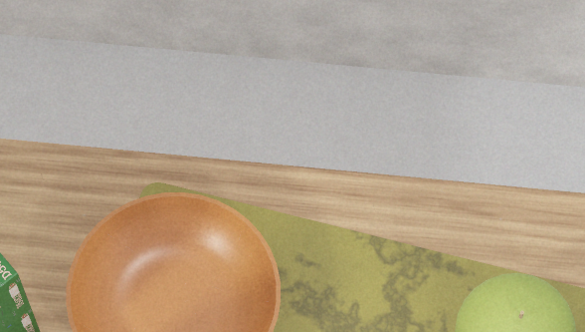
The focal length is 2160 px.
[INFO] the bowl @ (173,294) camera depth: 1.5 m
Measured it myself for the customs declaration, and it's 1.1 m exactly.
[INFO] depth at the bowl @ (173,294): 1.1 m
